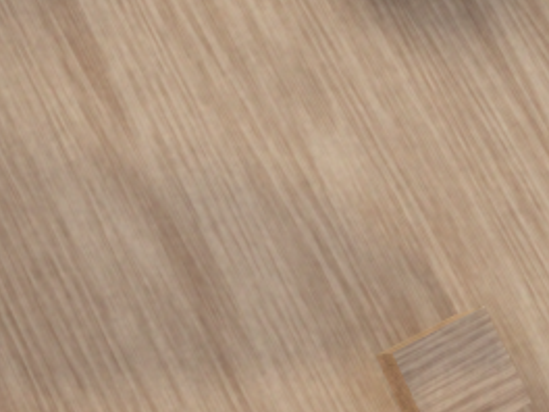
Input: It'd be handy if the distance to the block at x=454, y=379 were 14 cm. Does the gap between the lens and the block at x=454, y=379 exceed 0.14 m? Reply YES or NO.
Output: YES
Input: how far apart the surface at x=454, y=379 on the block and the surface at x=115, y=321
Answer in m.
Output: 0.113 m
